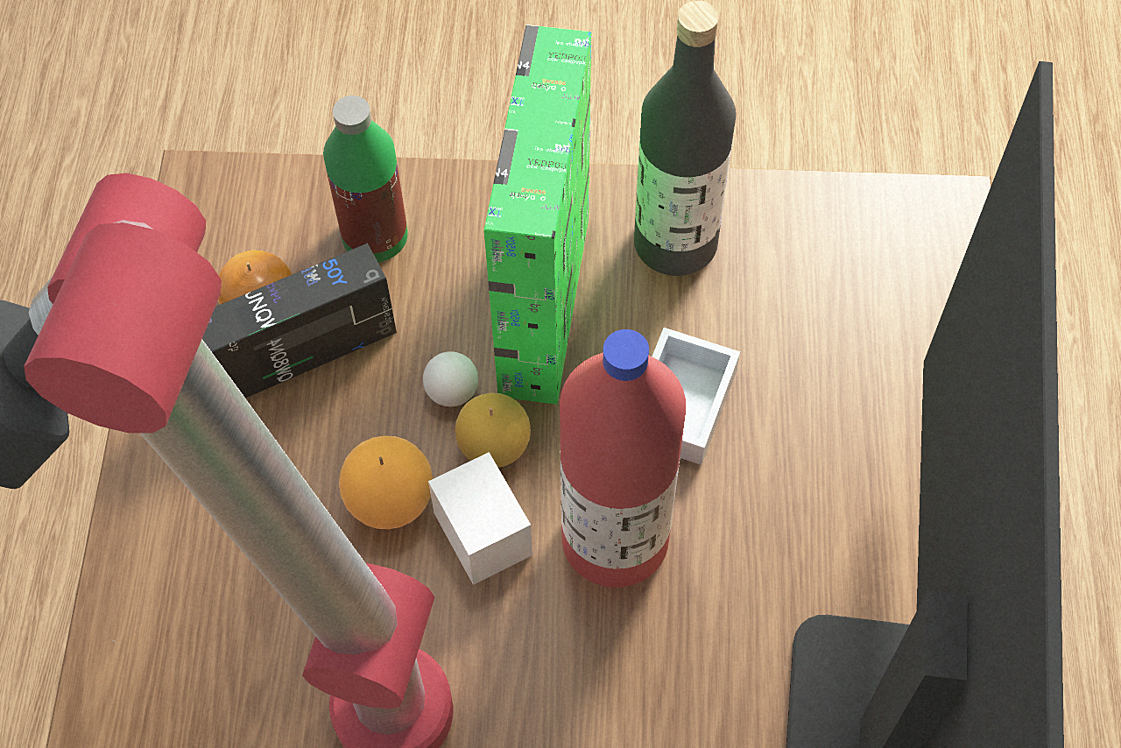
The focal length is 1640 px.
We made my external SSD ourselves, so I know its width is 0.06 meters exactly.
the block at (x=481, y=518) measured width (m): 0.06
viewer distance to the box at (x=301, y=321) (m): 1.35
